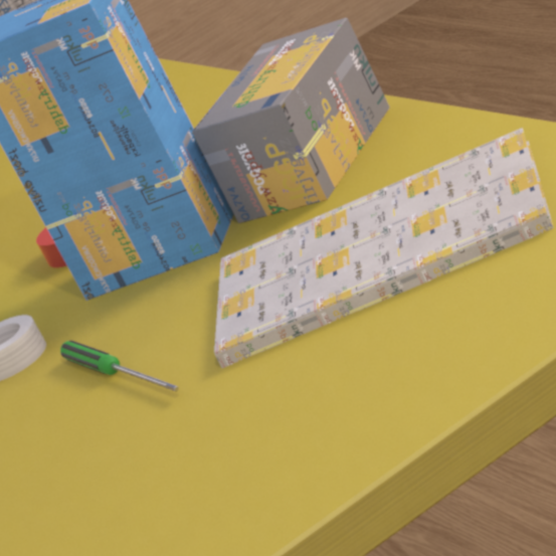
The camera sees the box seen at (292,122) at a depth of 1.42 meters.
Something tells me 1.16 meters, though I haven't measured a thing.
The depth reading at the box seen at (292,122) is 1.42 meters.
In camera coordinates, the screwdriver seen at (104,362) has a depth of 1.33 meters.
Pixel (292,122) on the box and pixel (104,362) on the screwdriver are 0.21 meters apart.
